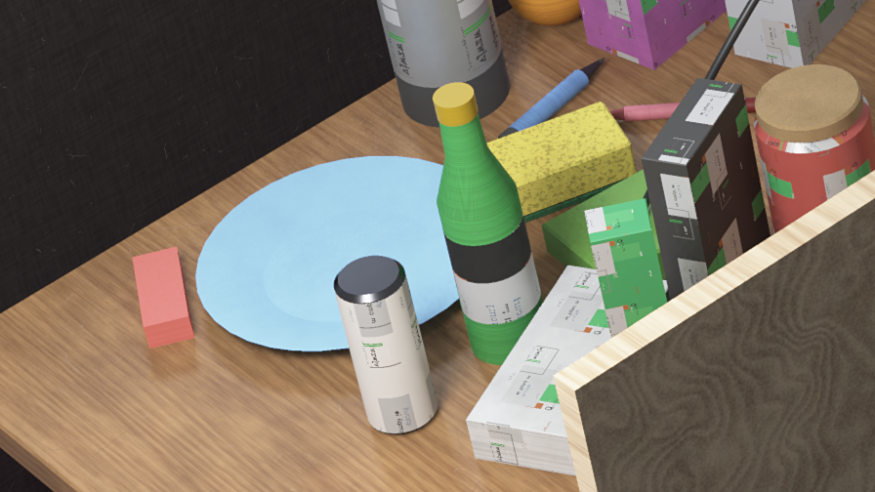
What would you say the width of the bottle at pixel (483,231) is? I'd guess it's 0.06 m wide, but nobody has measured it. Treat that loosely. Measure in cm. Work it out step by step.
Distance ≈ 362.4 cm
Endpoints: (444, 231), (523, 212)
Size in the image = √((523 − 444)² + (231 − 212)²) = 81 px
Focal length ≈ 4960 px
Real size = distance × size in the image ÷ focal length = 362.4 × 81 ÷ 4960 = 5.9 cm
